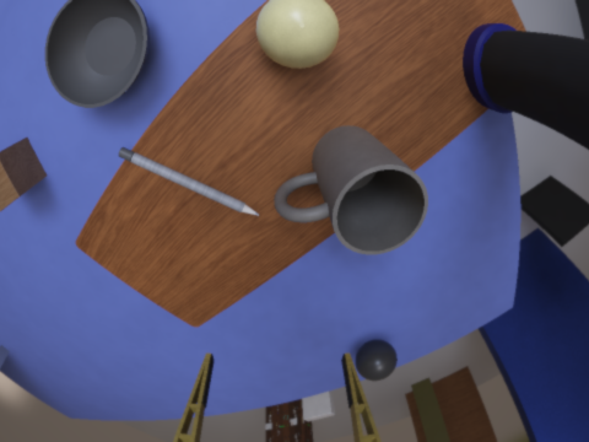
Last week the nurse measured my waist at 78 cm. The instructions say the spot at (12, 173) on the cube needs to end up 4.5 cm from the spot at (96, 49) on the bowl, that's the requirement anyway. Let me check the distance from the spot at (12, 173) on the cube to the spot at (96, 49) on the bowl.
~15 cm.
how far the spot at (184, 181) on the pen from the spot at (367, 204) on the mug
~16.4 cm.
